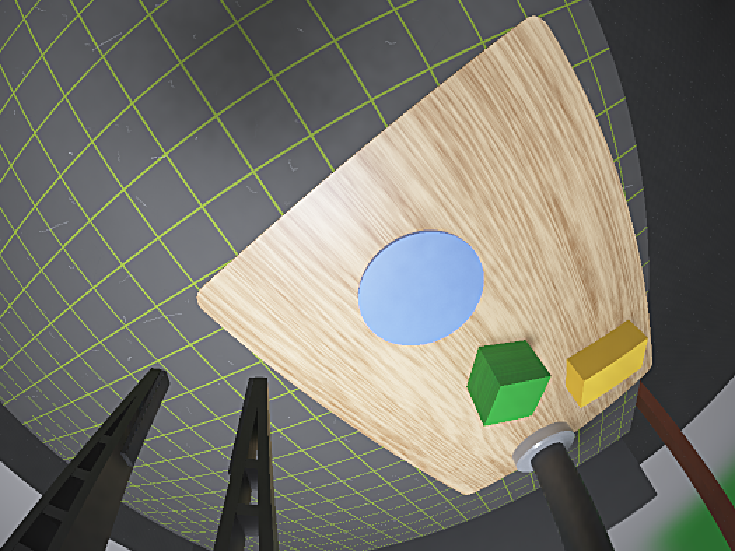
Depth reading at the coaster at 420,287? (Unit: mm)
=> 257
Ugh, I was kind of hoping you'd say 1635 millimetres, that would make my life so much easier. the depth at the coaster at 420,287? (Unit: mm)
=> 257
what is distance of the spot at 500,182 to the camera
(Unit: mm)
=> 231
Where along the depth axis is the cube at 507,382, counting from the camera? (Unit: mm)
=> 259
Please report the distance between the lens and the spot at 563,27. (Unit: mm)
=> 184
